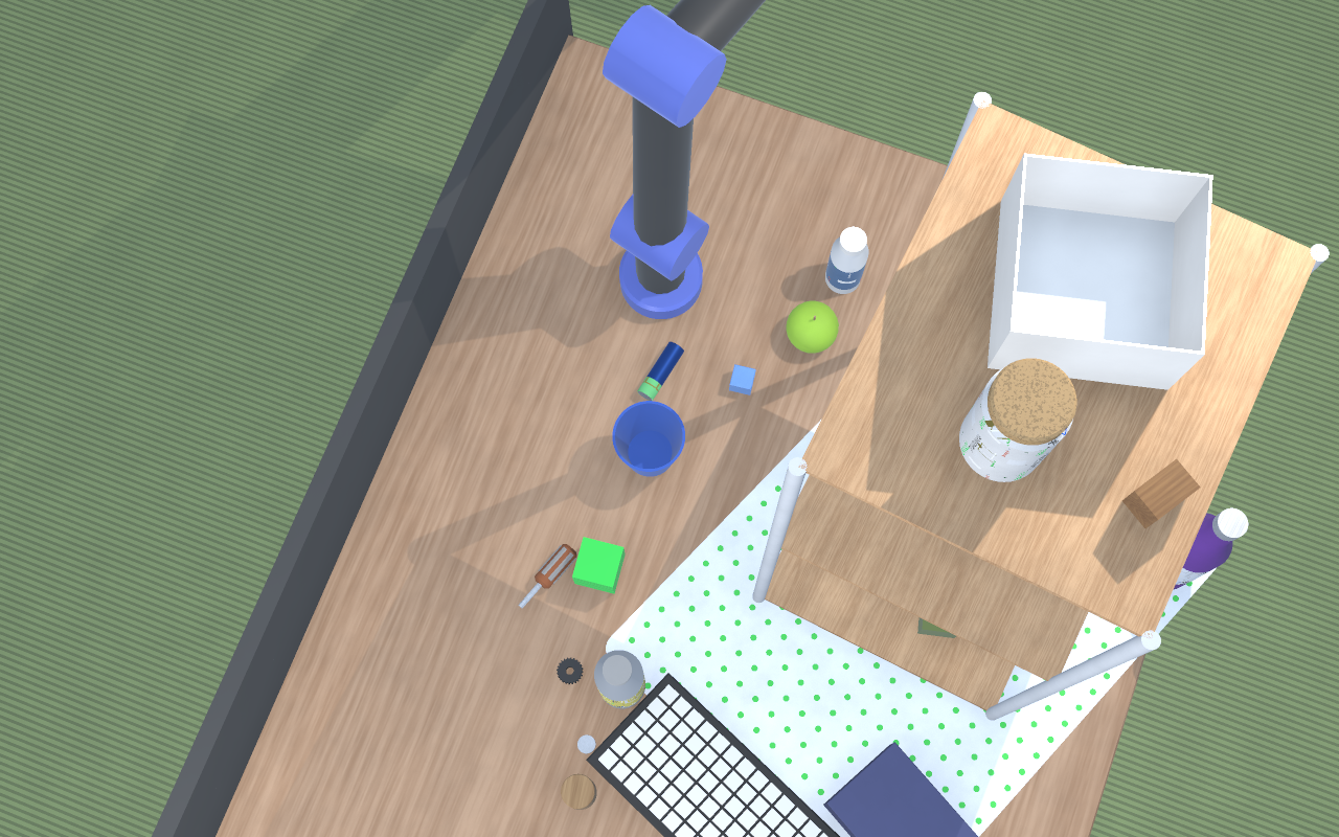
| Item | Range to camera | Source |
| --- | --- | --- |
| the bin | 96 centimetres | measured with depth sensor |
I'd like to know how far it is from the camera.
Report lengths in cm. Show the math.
Distance from the camera = 96.0 cm, as given
So the depth is 96.0 cm.
